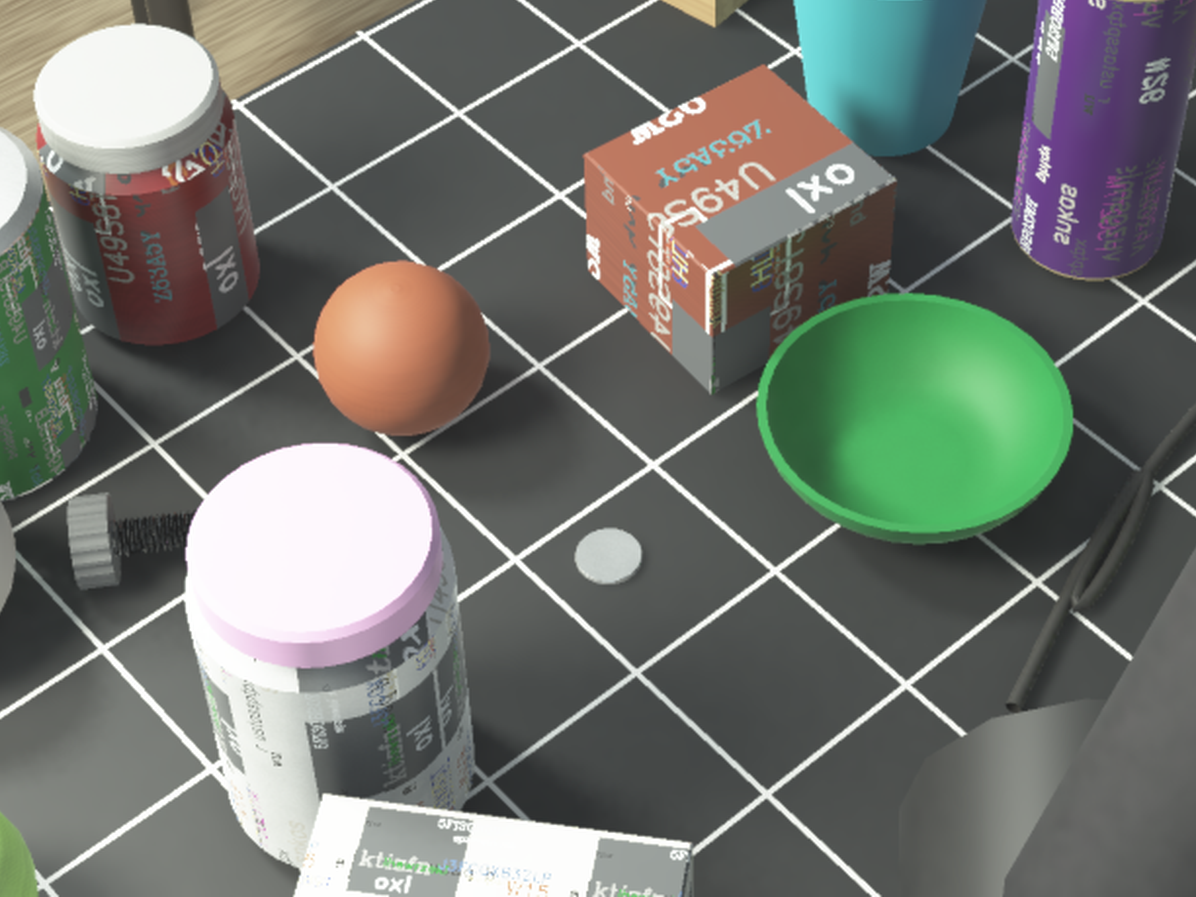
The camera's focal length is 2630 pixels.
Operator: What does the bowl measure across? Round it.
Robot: approx. 0.1 m
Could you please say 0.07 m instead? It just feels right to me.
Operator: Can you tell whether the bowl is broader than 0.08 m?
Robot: yes
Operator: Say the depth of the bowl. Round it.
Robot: approx. 0.87 m
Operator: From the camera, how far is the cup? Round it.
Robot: approx. 0.91 m
